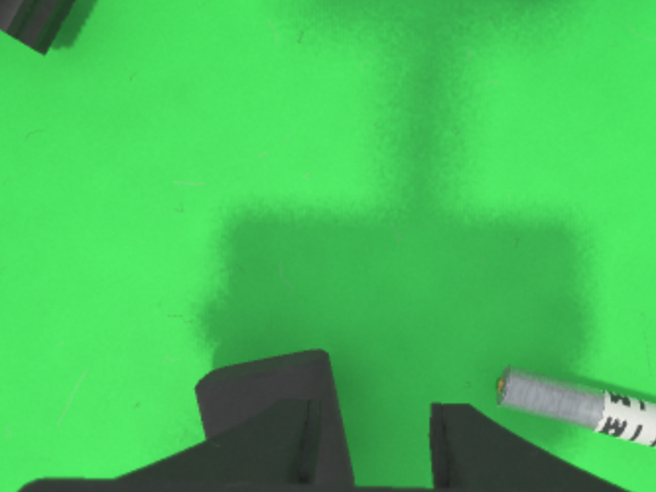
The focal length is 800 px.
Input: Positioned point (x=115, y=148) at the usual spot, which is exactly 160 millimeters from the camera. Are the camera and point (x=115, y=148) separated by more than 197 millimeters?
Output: no
